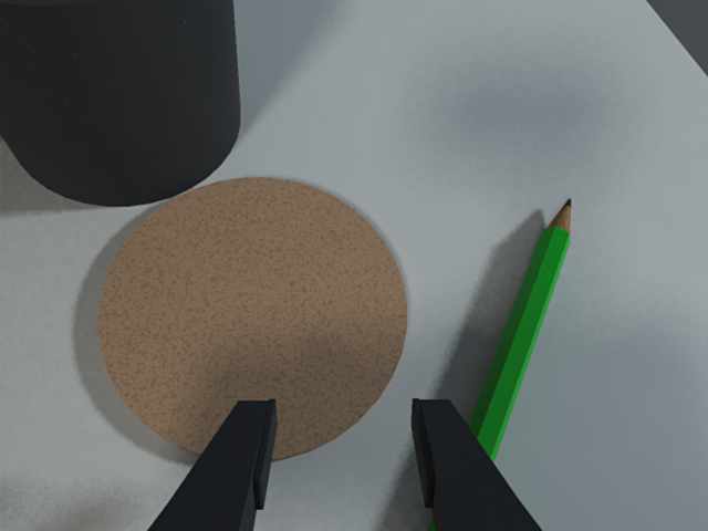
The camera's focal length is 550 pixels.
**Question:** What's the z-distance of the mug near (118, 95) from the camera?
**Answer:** The range from the camera to the mug near (118, 95) is 140 mm.

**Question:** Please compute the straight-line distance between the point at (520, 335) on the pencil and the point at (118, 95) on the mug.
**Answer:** The direct distance between the point at (520, 335) on the pencil and the point at (118, 95) on the mug works out to 132 mm.

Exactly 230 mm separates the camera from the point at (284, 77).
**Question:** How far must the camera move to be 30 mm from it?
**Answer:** Going by the figure you gave, it's 200 mm.

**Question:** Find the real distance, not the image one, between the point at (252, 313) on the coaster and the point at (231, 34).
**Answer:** The direct distance between the point at (252, 313) on the coaster and the point at (231, 34) works out to 89 mm.

